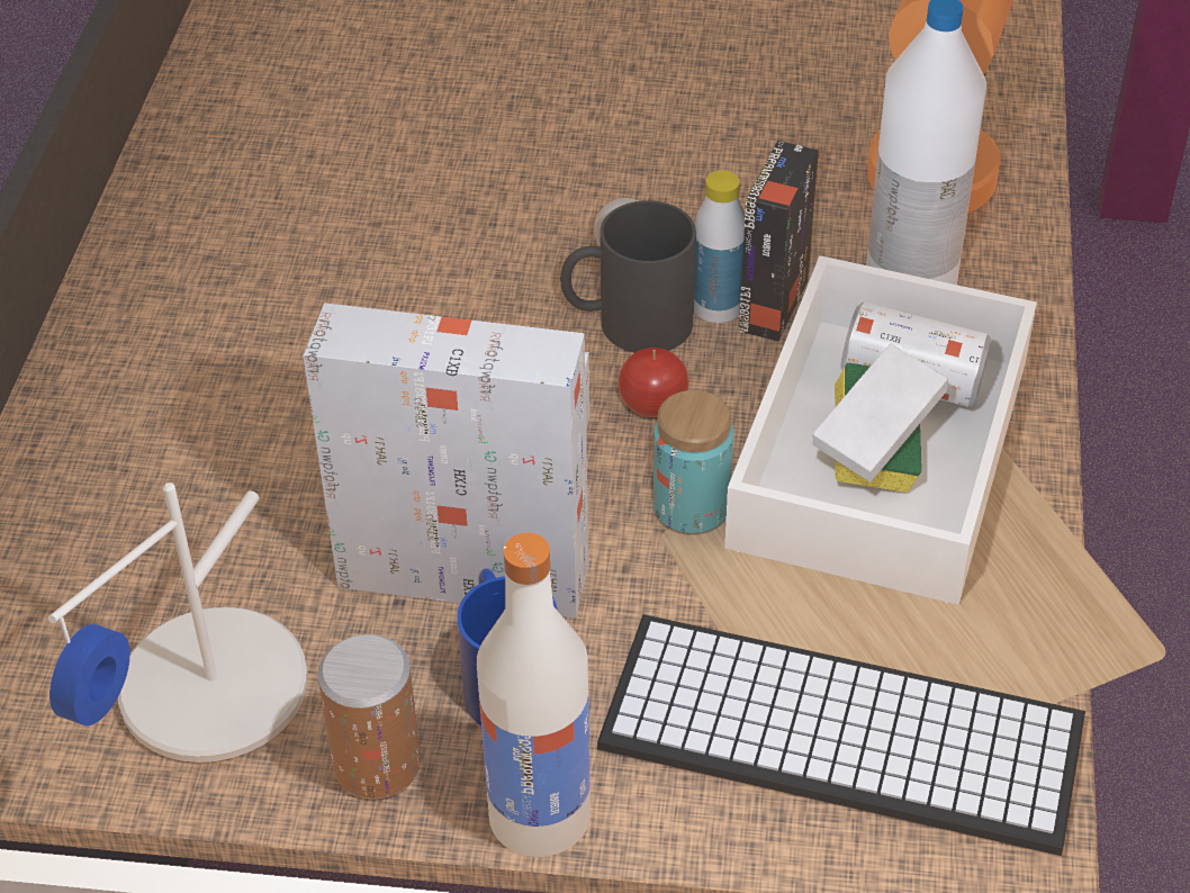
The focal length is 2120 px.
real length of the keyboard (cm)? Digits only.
36
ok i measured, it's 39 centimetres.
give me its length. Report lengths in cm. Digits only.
39
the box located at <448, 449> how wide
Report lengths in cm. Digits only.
23
